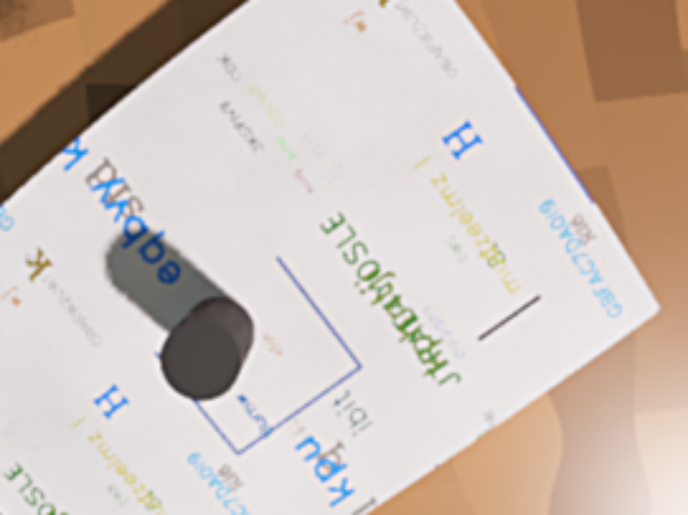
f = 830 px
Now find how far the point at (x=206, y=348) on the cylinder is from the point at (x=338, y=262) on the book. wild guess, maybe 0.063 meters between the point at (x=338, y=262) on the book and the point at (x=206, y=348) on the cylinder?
roughly 0.051 meters
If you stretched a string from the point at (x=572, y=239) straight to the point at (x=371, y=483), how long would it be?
roughly 0.097 meters
